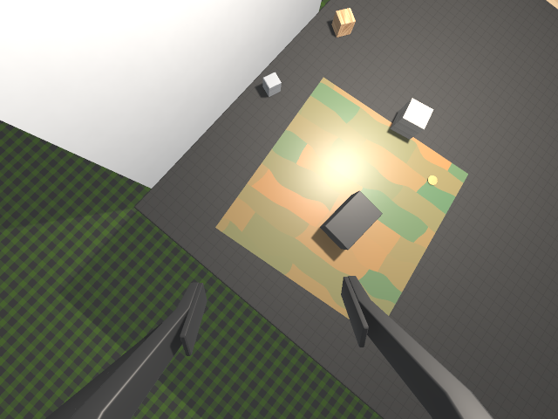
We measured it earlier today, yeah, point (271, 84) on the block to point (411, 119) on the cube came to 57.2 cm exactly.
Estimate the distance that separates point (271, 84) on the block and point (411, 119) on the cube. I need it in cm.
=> 57.2 cm
